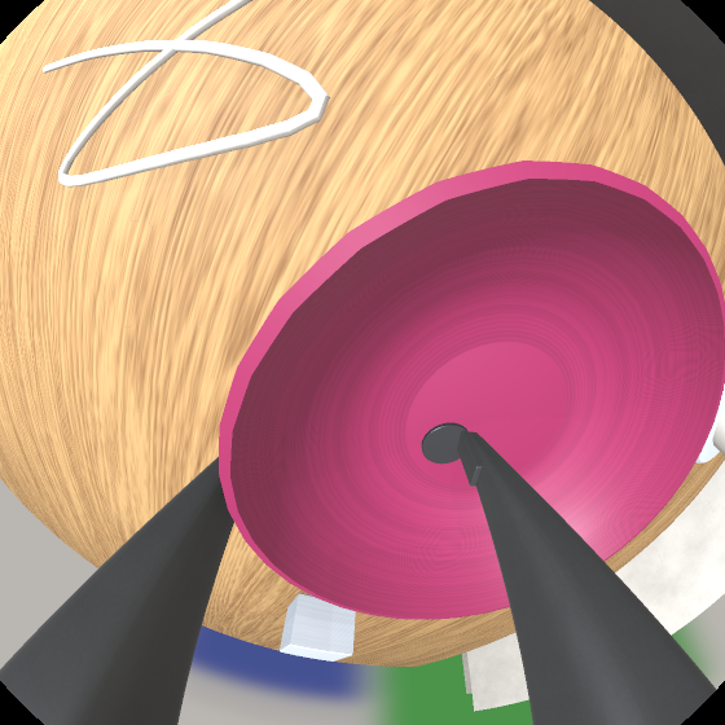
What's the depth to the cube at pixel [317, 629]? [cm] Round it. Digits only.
16
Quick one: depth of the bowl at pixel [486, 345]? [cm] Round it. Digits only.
10
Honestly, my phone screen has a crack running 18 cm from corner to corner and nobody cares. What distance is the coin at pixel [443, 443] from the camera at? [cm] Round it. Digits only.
11
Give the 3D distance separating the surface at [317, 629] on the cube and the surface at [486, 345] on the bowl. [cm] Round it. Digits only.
24
